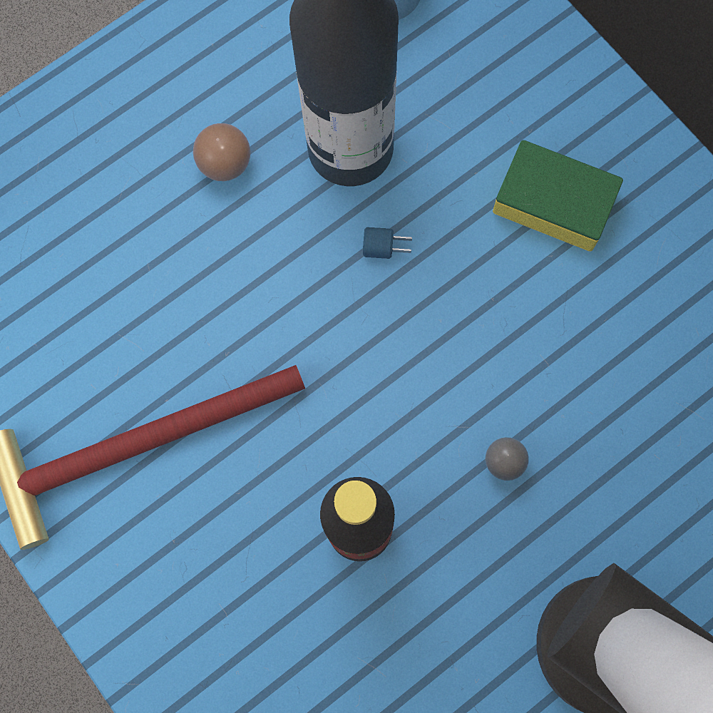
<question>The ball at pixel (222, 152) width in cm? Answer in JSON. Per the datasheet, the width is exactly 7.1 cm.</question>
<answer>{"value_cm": 7.1}</answer>
